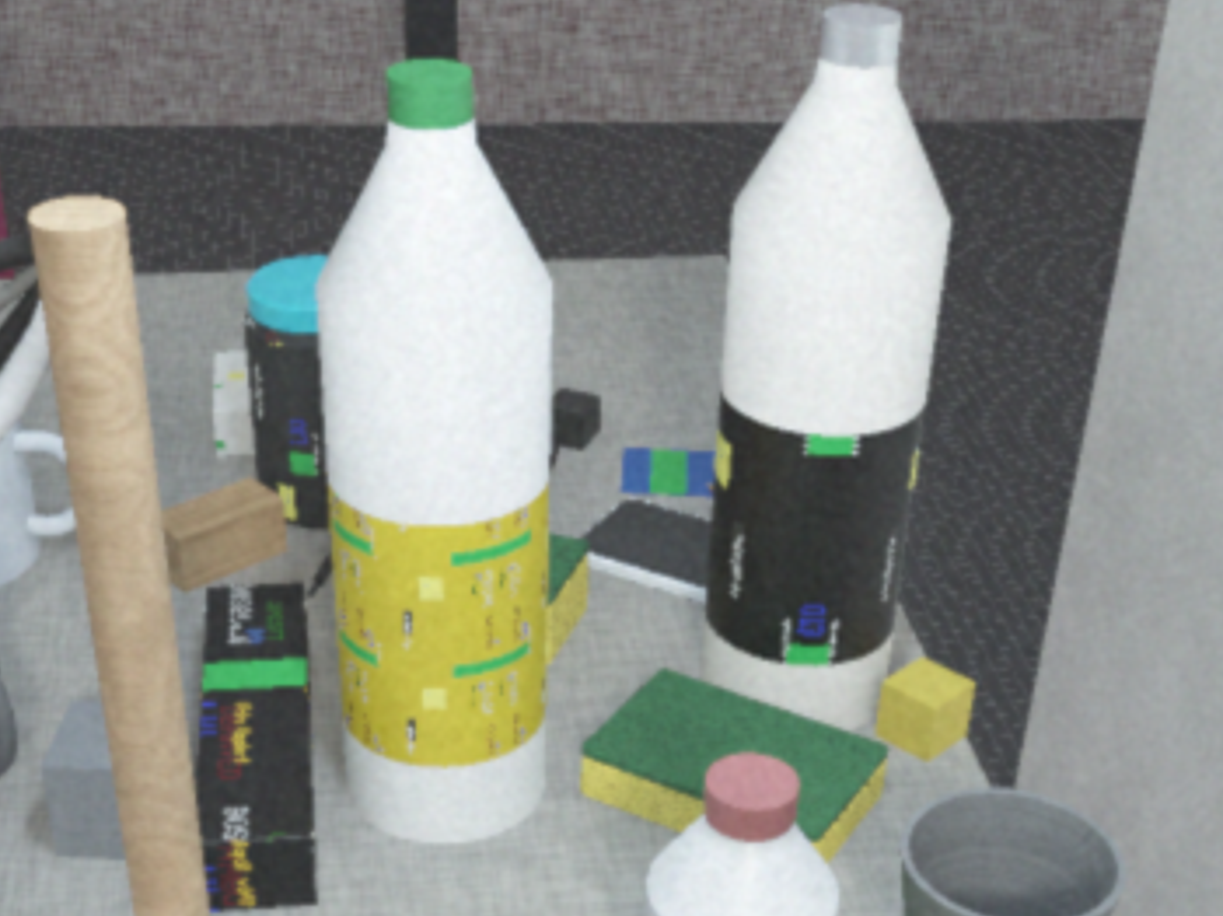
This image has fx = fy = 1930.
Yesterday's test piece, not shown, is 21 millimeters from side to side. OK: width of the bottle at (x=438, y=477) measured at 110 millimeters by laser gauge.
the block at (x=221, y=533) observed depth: 1288 millimeters
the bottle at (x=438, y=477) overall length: 413 millimeters
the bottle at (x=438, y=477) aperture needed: 110 millimeters
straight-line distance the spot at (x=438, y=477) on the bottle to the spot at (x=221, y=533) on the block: 382 millimeters
